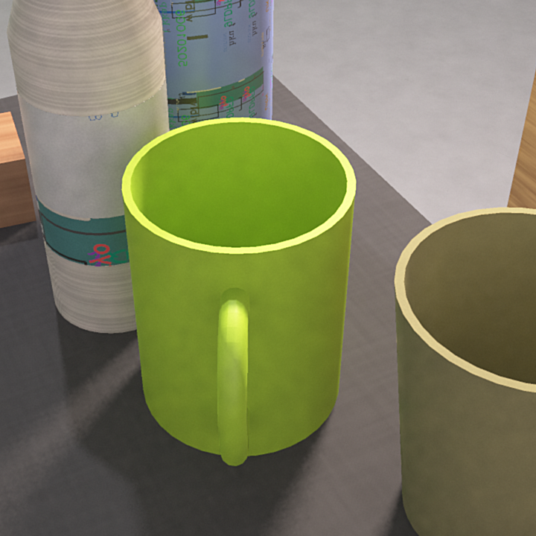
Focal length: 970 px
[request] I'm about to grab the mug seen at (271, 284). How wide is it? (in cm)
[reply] 8 cm
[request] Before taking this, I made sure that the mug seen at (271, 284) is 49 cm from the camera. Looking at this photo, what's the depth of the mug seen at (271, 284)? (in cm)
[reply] 49 cm
